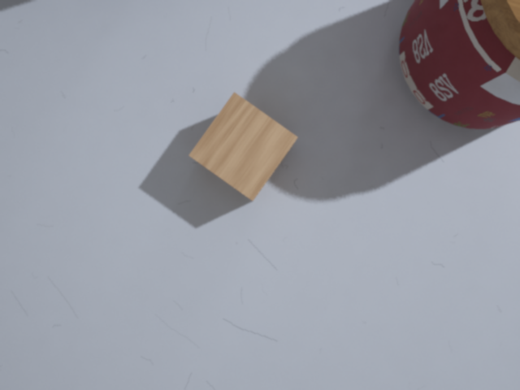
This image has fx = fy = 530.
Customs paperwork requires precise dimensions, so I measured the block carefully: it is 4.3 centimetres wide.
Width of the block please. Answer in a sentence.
The stated value is 4.3 centimetres.
